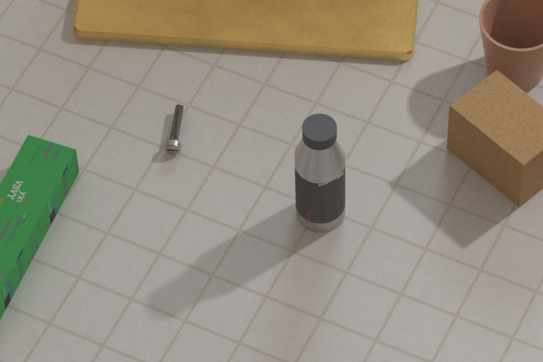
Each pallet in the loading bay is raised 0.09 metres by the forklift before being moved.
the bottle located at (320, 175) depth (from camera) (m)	2.12
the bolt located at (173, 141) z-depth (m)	2.24
